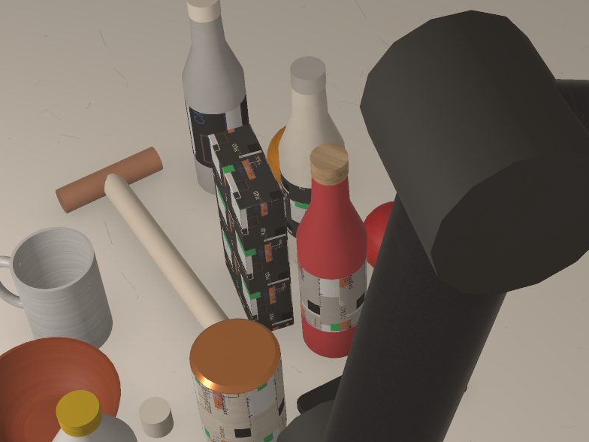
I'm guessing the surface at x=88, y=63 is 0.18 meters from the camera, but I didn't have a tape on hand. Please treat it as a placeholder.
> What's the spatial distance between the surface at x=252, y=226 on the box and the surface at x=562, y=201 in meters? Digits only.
0.453
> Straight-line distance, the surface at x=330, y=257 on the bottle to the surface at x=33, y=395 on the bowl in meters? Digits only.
0.304
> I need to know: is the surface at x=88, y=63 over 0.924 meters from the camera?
yes
